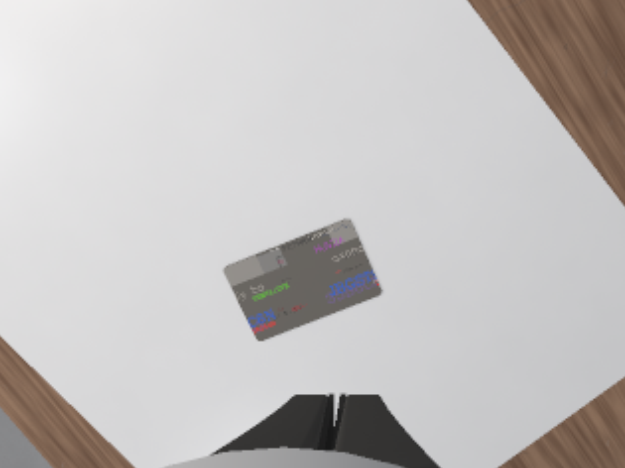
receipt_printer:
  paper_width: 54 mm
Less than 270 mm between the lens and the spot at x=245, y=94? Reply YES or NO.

NO

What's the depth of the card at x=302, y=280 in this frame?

393 mm

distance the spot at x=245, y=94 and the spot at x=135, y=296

146 mm

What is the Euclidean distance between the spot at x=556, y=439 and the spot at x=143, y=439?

272 mm

